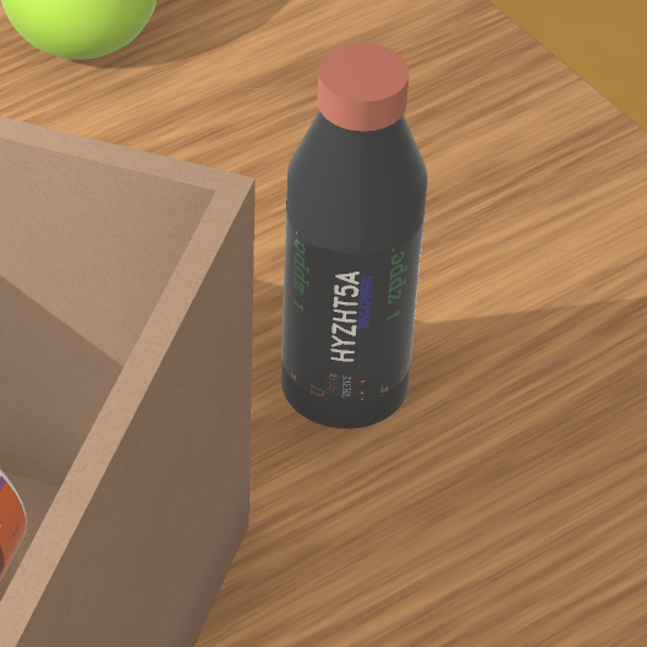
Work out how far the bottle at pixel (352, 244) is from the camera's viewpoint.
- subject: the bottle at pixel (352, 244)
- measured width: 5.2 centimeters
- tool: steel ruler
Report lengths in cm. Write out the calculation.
Actual span ≈ 5.2 cm (from the question)
Opposite edges: (285, 233), (421, 238)
Span in pixels = √((421 − 285)² + (238 − 233)²) = 136 px
Focal length ≈ 2310 px
Distance from the camera = focal length × actual span / span in pixels = 2310 × 5.2 / 136 = 88.3 cm
